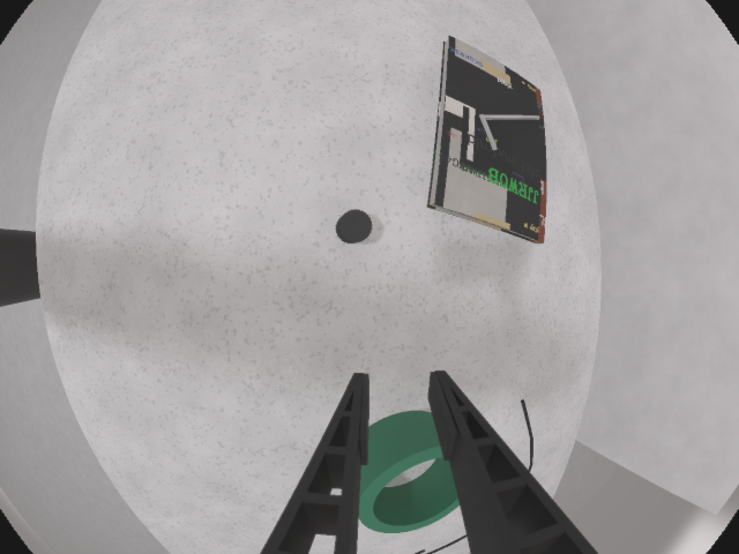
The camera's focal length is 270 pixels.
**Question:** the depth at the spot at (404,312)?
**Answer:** About 18.2 centimetres.

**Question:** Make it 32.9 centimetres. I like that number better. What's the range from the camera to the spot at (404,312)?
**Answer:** About 18.2 centimetres.

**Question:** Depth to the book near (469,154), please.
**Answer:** About 17.6 centimetres.

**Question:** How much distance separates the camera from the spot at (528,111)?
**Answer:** About 19.3 centimetres.

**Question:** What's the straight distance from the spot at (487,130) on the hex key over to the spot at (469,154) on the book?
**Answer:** About 3 centimetres.

